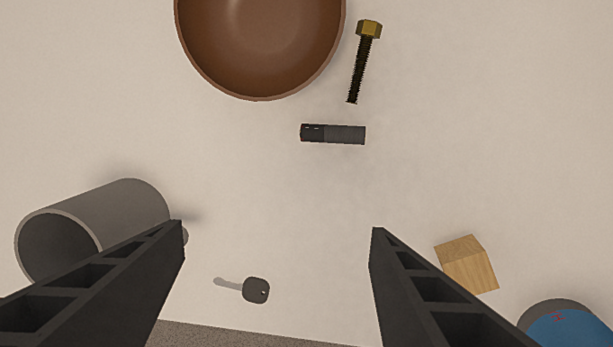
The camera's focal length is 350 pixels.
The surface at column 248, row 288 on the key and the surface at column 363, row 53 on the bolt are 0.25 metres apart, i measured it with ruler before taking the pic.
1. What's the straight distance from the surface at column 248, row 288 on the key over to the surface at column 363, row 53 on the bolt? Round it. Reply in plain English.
From the surface at column 248, row 288 on the key to the surface at column 363, row 53 on the bolt it is 0.25 metres.
